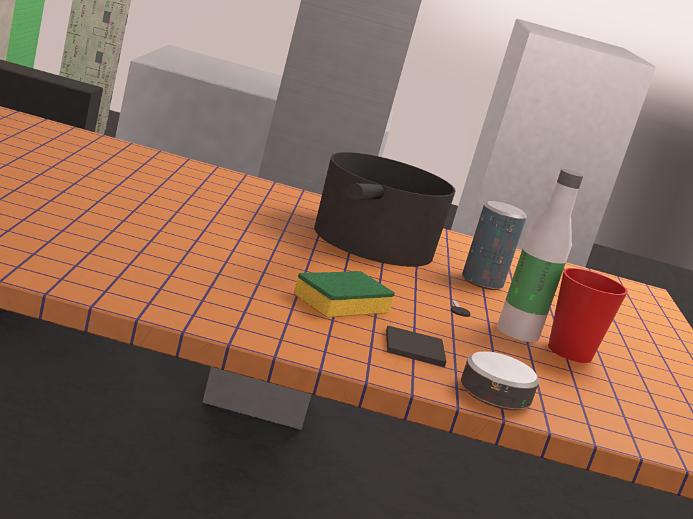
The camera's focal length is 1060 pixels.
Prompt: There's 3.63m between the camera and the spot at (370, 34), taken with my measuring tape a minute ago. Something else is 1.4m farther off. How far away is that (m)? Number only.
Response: 5.03

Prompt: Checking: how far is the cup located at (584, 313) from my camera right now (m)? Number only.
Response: 1.89

